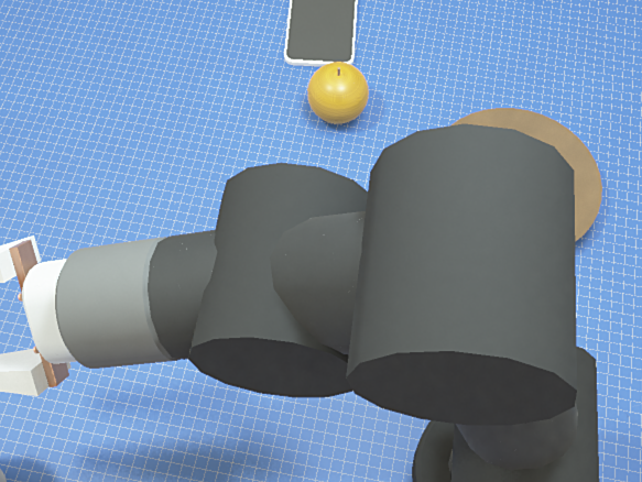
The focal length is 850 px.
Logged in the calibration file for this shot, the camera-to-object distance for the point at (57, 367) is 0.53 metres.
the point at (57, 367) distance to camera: 0.53 metres
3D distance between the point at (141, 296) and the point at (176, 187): 0.374 metres
